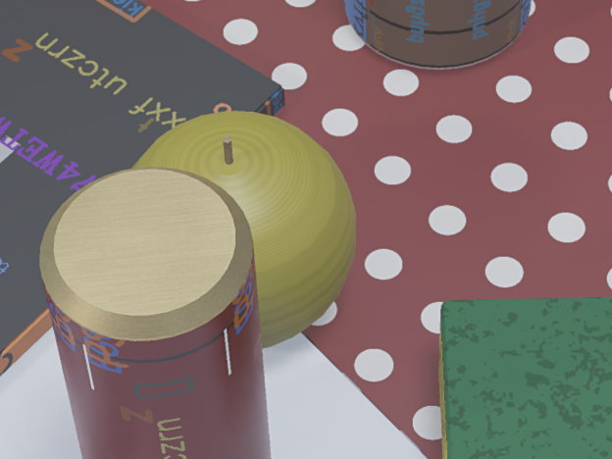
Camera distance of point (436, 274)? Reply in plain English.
66.5cm, roughly.

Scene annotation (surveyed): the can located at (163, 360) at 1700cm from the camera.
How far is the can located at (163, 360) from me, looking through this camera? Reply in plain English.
Roughly 50.6cm. The 1700cm figure must have the wrong number or unit.

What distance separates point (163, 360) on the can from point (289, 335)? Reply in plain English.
Close to 12.4cm.

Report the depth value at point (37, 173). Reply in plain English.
Close to 68.2cm.

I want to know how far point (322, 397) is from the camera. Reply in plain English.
63.9cm.

